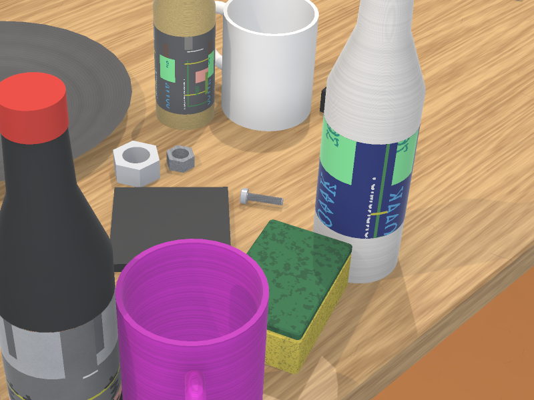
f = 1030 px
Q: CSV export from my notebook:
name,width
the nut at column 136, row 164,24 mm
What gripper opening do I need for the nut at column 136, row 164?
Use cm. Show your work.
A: Real span ≈ 2.4 cm (your figure)
There's nothing to calculate: the width is 2.4 cm.
